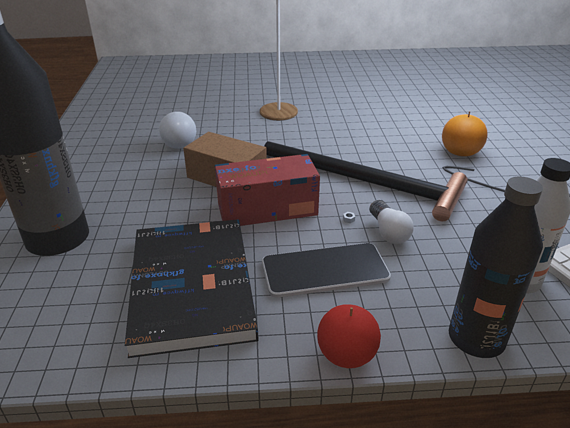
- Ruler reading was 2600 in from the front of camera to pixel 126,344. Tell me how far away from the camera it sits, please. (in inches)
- Roughly 22 in. The 2600 in figure must have the wrong number or unit.
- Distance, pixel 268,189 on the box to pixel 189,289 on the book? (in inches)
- 8 in
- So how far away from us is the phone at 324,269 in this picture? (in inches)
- 26 in
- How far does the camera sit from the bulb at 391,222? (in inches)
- 27 in
